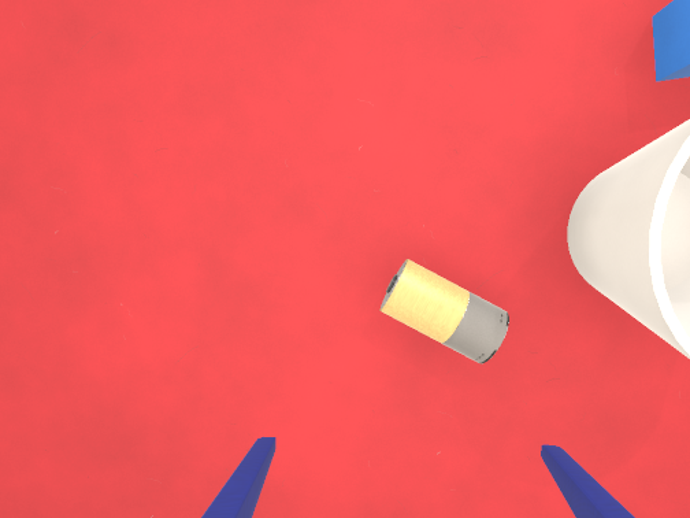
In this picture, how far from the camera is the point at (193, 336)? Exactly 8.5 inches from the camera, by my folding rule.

8.5 inches

